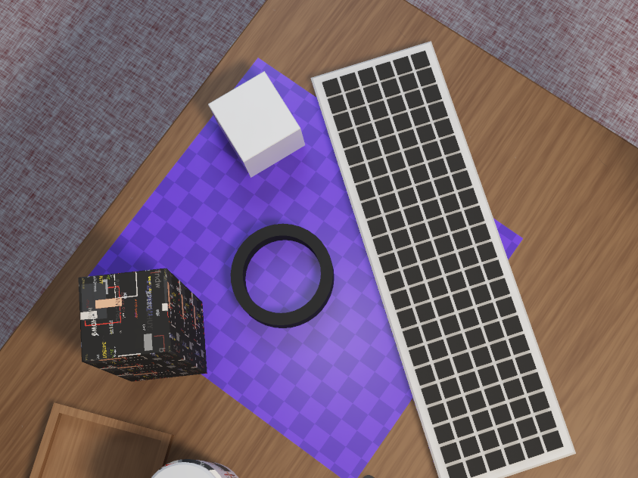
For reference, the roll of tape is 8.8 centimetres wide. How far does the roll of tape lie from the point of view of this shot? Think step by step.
Real size = 8.8 cm, as given
Edges: (246, 312), (319, 239)
Size in pixels = √((319 − 246)² + (312 − 239)²) = 103 px
Focal length ≈ 1250 px
Distance from the camera = focal length × real size ÷ size in pixels = 1250 × 8.8 ÷ 103 = 106.8 cm
